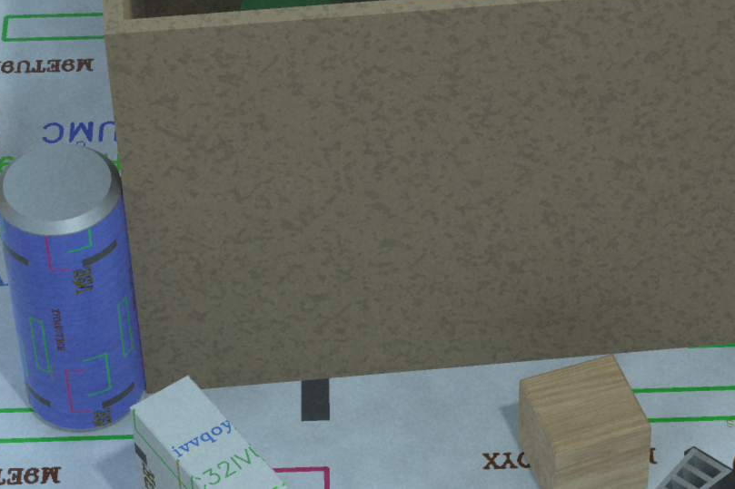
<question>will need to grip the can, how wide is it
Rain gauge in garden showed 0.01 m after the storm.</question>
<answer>0.05 m.</answer>
